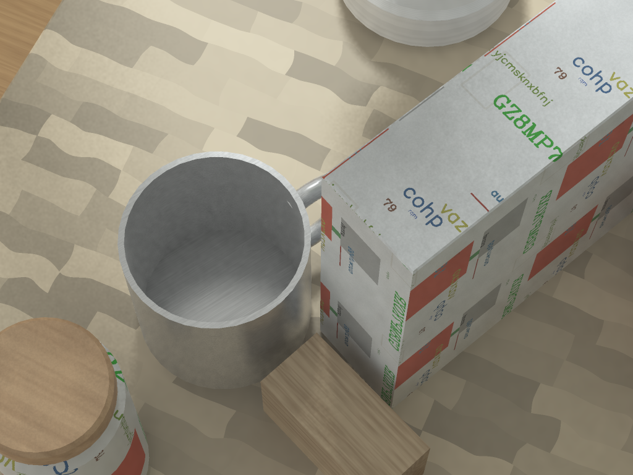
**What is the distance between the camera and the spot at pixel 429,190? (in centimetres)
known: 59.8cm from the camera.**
59.8cm

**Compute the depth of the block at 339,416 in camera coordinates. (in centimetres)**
70cm

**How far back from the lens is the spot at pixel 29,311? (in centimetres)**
77.2cm

